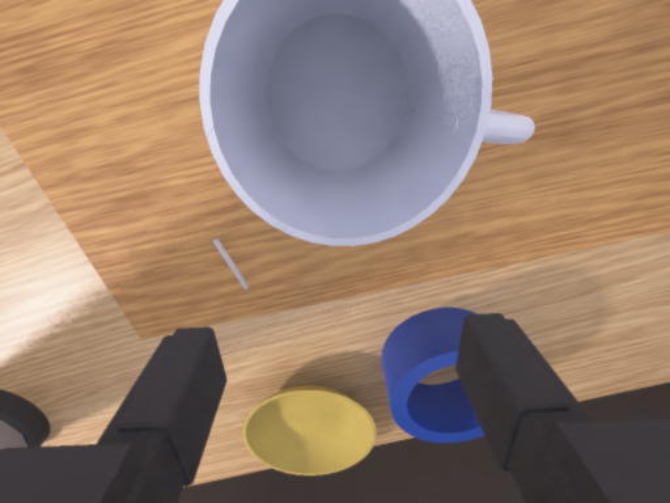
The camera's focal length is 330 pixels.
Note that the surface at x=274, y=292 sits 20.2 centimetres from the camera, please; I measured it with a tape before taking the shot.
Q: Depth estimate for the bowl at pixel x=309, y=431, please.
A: about 25.8 centimetres
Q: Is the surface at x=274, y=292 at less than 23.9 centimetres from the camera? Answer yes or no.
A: yes
